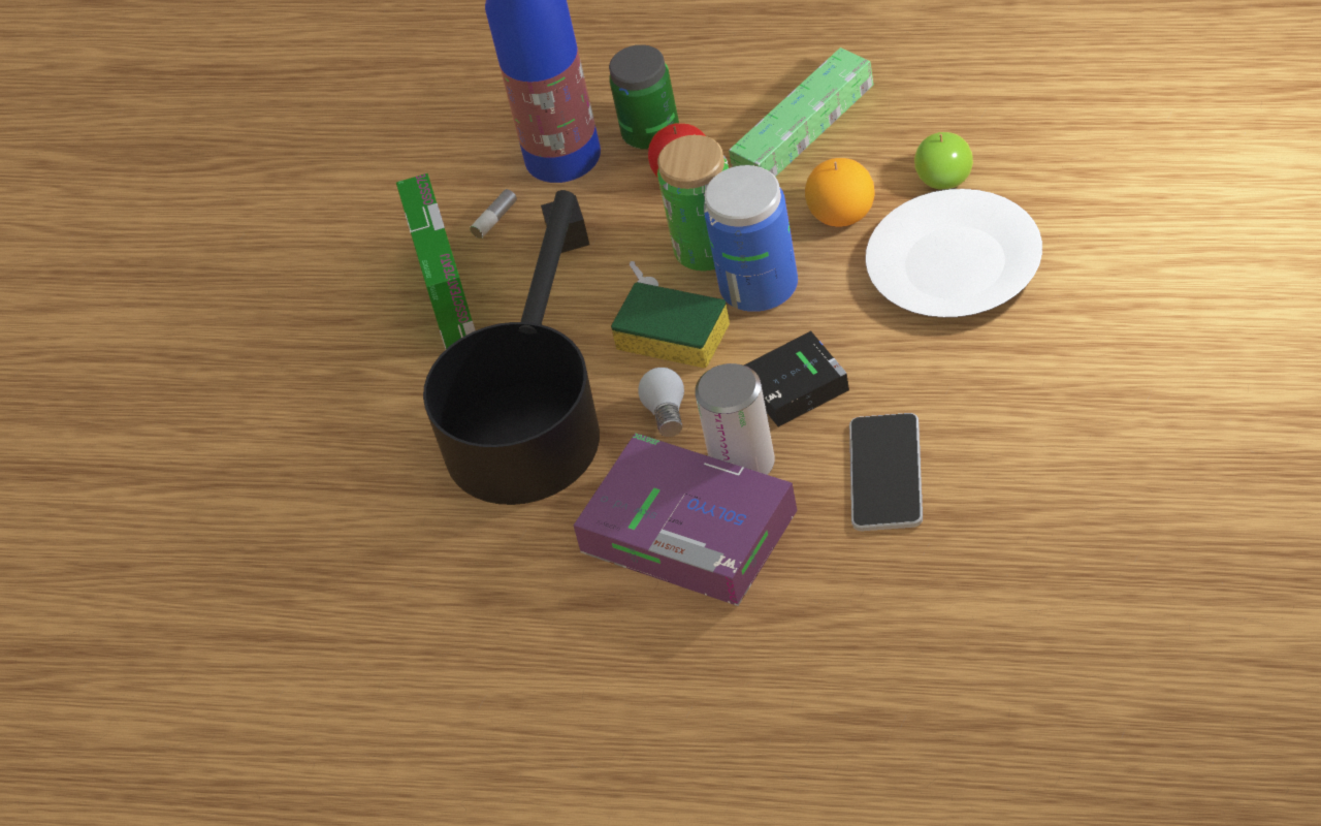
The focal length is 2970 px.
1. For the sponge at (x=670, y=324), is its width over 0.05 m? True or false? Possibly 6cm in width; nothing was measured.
True
